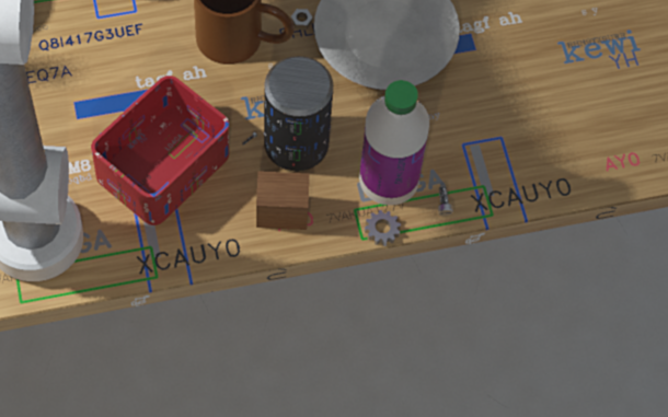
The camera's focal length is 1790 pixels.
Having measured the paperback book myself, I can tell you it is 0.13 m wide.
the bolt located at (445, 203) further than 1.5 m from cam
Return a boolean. true
